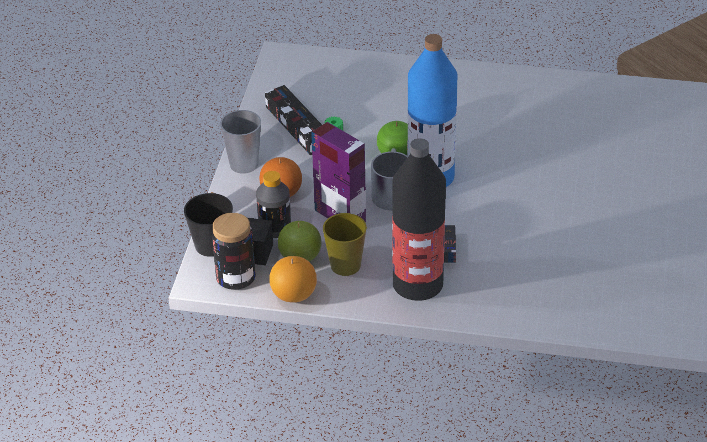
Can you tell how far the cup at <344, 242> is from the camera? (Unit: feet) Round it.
9 ft
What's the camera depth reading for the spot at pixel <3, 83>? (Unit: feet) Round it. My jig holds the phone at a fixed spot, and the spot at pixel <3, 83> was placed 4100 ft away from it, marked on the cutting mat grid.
That 4100 ft doesn't fit this picture. I'd estimate 14 ft.
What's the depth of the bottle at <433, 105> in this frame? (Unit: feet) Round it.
10 ft
